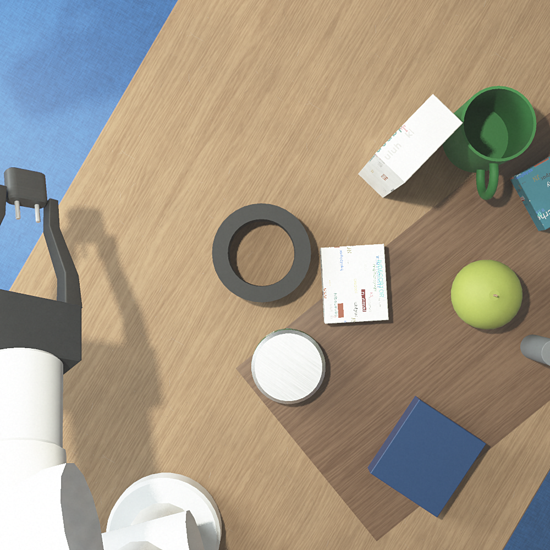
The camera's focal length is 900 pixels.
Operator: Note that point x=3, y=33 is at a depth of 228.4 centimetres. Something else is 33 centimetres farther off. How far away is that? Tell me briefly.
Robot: That would be 261.4 centimetres.
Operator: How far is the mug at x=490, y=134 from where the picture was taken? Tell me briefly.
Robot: Depth: 128.1 centimetres.
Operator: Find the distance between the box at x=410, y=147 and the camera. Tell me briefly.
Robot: It's 106.4 centimetres away.
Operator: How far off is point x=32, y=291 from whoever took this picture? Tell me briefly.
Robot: 128.7 centimetres.
